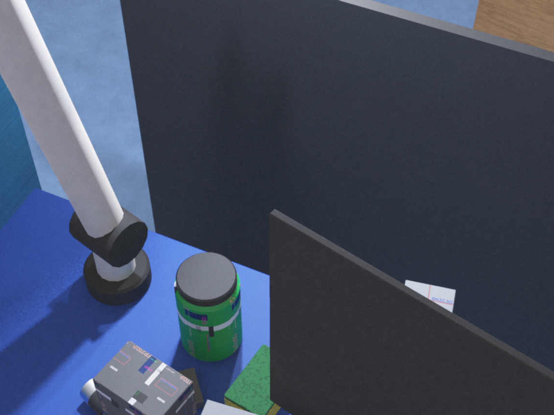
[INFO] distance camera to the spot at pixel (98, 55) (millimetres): 2711
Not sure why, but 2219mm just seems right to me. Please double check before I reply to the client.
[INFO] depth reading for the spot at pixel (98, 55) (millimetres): 2711
